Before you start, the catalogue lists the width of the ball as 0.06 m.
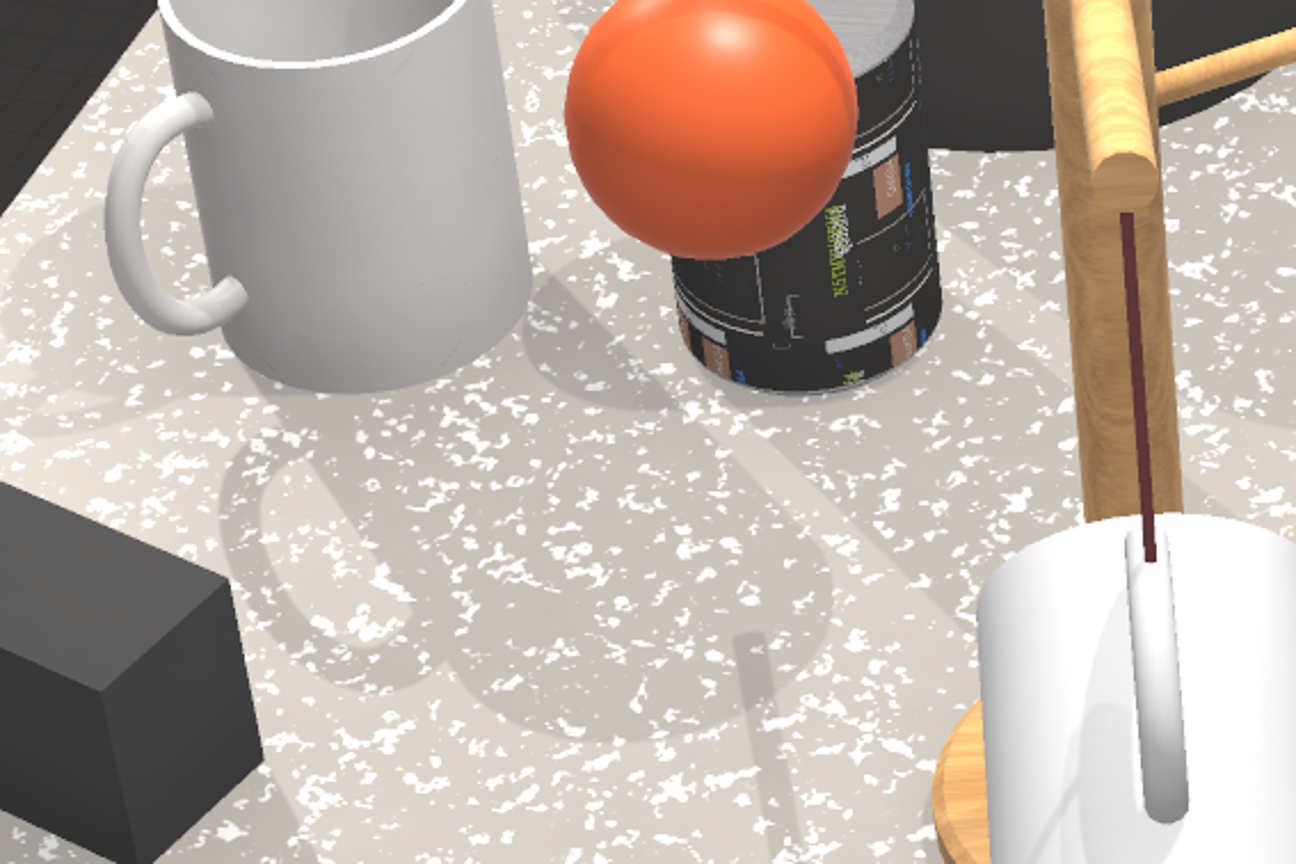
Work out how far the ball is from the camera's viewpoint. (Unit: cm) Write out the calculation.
Physical size = 6.0 cm (from the question)
Edge pixels: (608, 217), (814, 10)
Apparent size = sqrt((814 - 608)^2 + (217 - 10)^2) = 292 px
Focal length: about 5700 px
Distance from the camera = focal length * physical size / apparent size = 5700 * 6.0 / 292 = 117.1 cm
